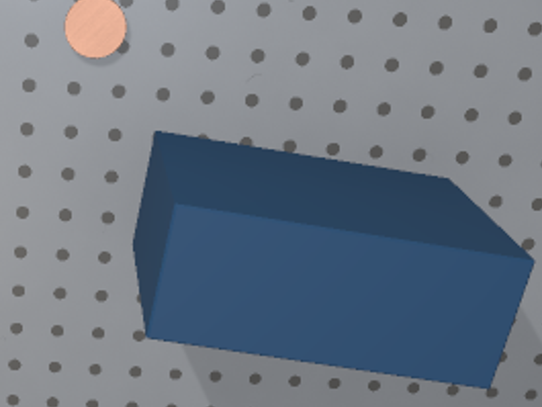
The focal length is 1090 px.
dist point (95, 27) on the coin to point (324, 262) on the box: 11.8 cm.
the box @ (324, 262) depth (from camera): 32.9 cm.
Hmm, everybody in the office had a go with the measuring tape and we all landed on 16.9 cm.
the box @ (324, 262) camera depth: 16.9 cm.
